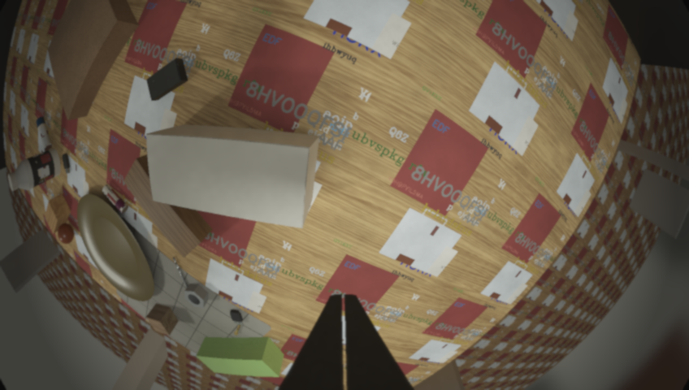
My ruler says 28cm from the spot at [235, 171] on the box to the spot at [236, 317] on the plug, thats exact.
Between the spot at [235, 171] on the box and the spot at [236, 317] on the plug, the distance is 28cm.
